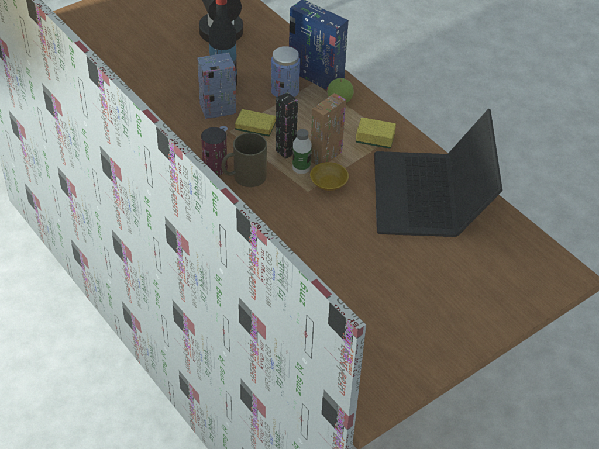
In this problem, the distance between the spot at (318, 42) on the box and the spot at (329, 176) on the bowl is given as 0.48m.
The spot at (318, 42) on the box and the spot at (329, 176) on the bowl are 0.48m apart.
